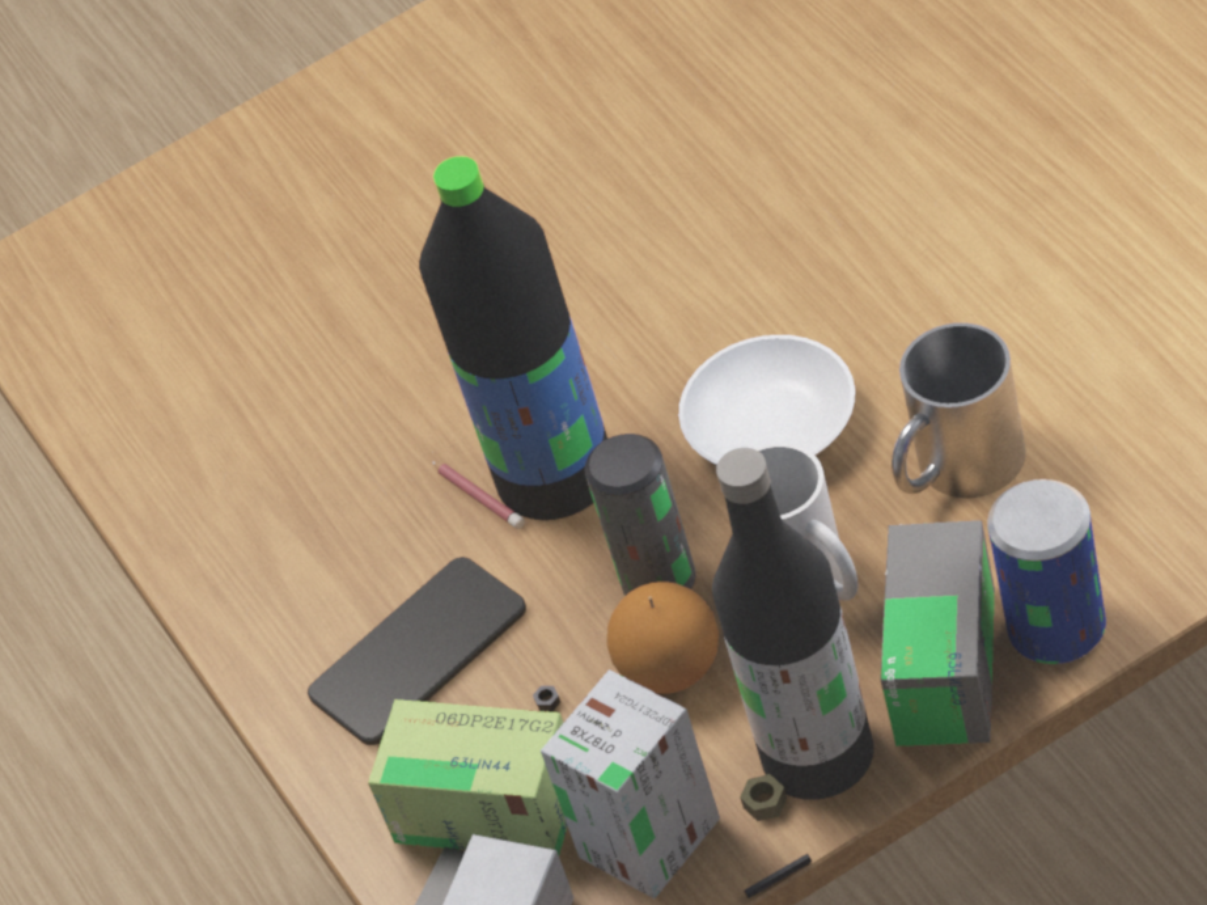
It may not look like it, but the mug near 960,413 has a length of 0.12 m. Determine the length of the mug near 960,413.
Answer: 0.12 m
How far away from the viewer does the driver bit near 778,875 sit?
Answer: 2.34 m
